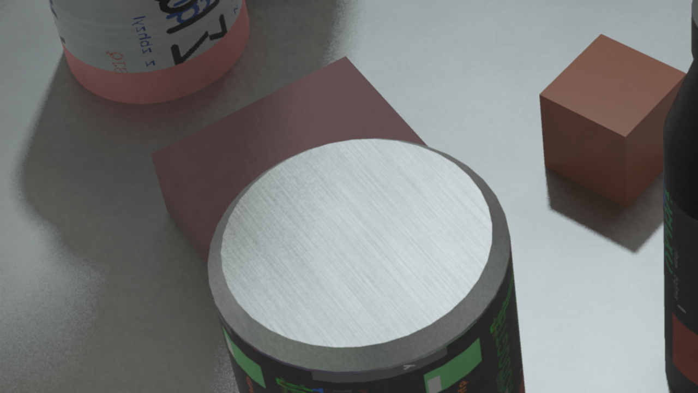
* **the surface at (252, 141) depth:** 613 millimeters.
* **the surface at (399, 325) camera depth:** 452 millimeters.
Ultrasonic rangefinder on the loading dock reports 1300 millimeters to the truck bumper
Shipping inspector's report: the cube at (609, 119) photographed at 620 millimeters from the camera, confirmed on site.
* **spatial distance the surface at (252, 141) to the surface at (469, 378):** 176 millimeters.
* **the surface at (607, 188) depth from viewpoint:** 640 millimeters.
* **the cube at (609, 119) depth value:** 620 millimeters.
